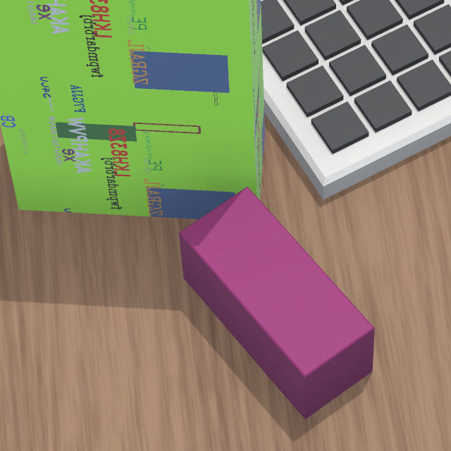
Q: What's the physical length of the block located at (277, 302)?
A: 8.2 centimeters.
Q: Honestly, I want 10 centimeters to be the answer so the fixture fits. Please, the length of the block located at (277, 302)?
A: 8.2 centimeters.
